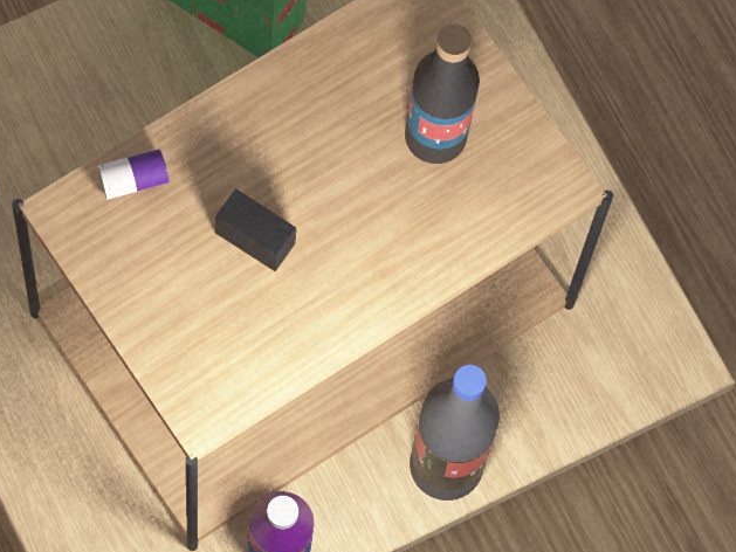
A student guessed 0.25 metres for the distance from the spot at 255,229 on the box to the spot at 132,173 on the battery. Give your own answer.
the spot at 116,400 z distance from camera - 3.22 metres
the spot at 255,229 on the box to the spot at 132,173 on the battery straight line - 0.13 metres
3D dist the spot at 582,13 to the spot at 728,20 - 0.19 metres
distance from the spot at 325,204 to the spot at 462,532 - 0.99 metres
